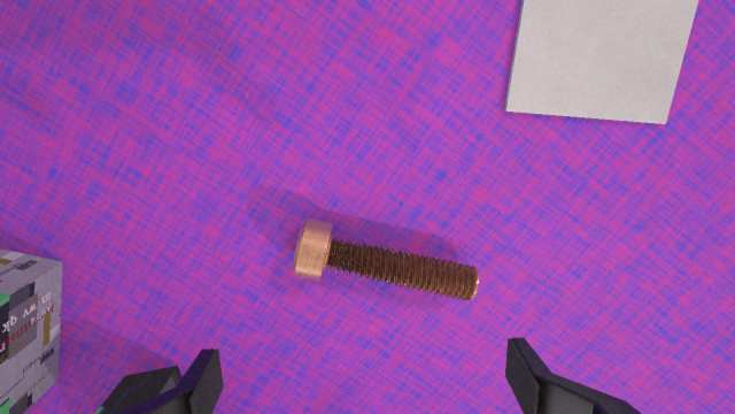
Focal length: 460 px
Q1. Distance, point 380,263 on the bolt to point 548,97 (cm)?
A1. 12 cm

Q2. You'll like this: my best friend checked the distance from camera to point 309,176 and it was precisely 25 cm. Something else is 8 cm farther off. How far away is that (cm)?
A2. It works out to 33 cm.

